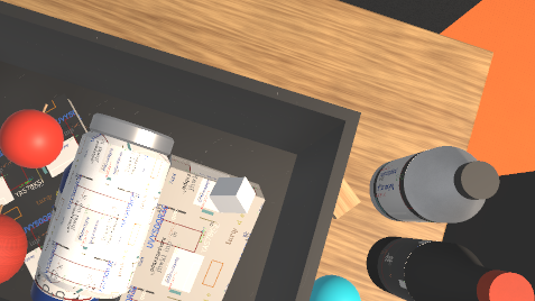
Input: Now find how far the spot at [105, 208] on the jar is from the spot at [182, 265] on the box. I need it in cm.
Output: About 13.4 cm.
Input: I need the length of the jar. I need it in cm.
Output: Somewhere around 13.1 cm.
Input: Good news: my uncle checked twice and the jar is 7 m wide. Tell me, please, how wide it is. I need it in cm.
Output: That 7 m doesn't fit this picture. I'd estimate 7 cm.
